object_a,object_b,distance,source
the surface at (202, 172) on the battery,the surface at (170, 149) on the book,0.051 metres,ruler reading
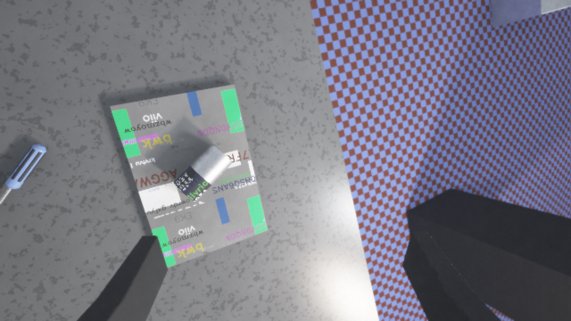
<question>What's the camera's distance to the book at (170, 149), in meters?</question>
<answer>0.325 metres</answer>
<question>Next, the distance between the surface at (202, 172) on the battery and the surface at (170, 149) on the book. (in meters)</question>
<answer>0.051 metres</answer>
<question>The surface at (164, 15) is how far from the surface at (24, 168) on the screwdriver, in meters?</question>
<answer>0.212 metres</answer>
